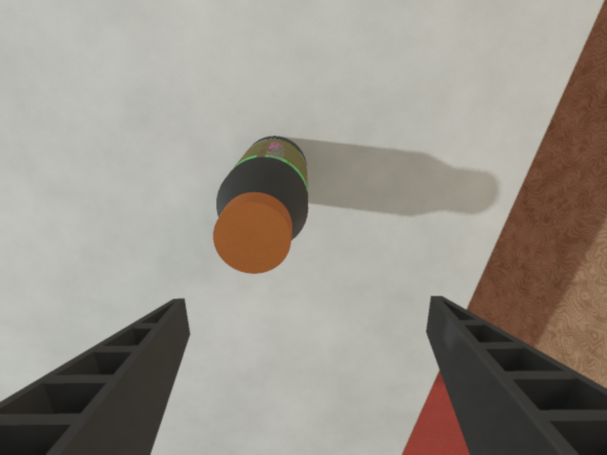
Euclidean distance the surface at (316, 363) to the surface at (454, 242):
15.3 cm.
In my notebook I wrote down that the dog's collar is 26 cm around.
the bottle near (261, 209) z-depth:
13.8 cm.
